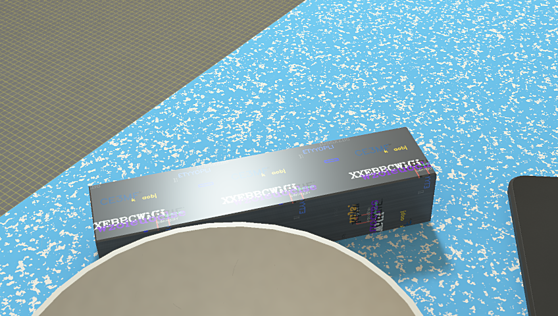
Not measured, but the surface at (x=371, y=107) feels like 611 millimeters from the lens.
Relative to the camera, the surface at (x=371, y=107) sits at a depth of 546 millimeters.
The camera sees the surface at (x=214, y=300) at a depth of 394 millimeters.
